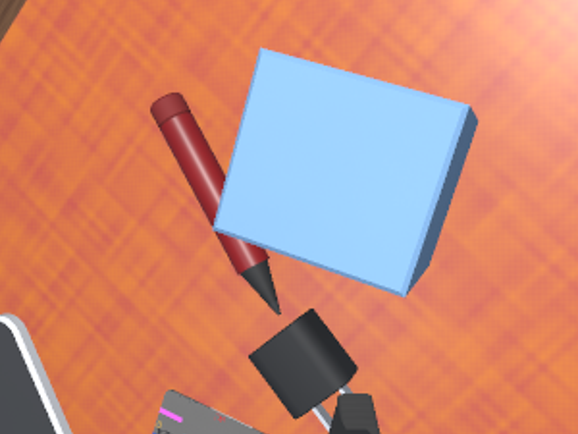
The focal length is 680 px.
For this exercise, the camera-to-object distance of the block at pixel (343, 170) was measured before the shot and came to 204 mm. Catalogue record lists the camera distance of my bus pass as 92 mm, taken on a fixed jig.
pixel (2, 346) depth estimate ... 326 mm.
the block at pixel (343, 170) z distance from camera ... 204 mm.
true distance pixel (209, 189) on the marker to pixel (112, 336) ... 92 mm.
